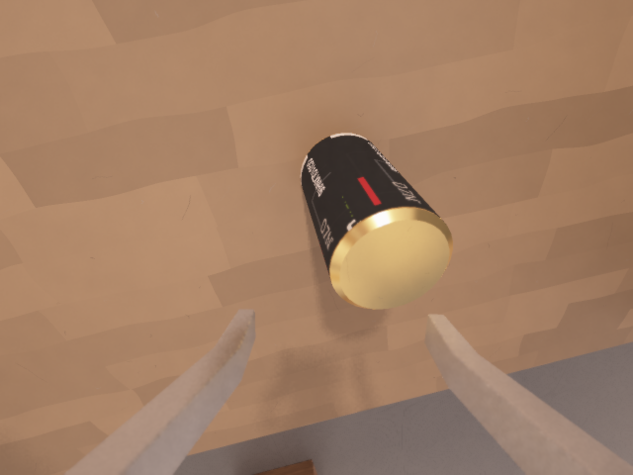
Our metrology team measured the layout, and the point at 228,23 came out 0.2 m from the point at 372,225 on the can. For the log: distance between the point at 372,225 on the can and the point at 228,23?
0.2 m

